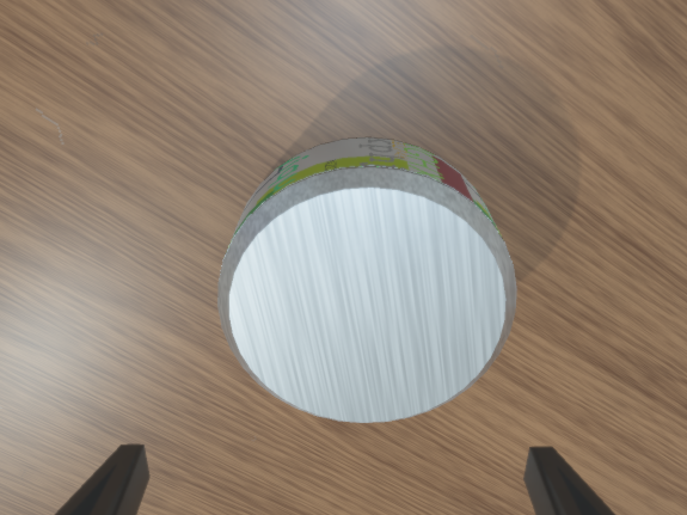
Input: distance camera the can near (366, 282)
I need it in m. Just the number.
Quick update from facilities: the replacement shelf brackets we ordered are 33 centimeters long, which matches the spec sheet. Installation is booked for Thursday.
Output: 0.166
